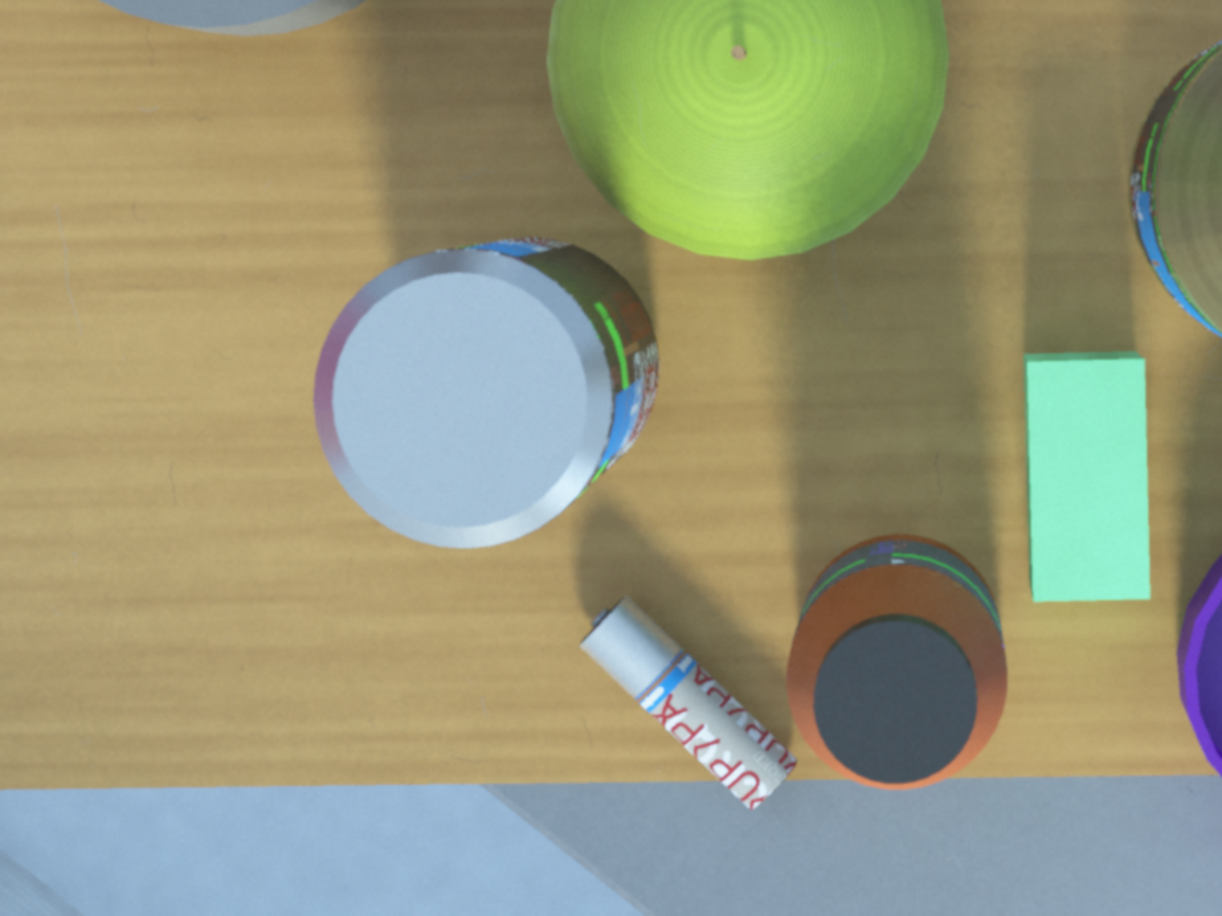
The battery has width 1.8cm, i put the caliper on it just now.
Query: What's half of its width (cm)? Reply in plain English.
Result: That would be 0.9cm.
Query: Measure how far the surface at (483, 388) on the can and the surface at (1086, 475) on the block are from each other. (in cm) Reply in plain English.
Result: I get 18.9cm.
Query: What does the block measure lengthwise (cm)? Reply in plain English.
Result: 6.2cm end to end.
